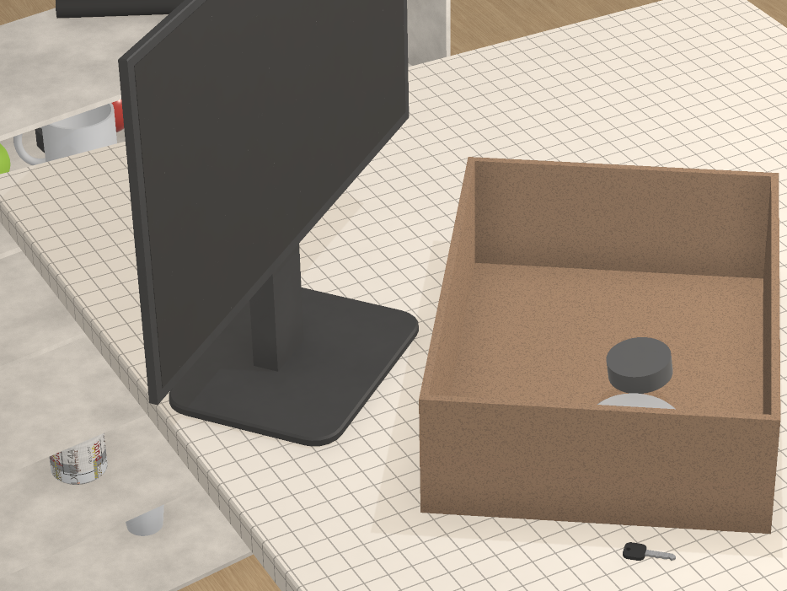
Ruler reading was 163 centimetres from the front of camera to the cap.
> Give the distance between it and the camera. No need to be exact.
163 centimetres
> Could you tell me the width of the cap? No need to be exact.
About 4 centimetres
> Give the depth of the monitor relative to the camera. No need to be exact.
About 155 centimetres
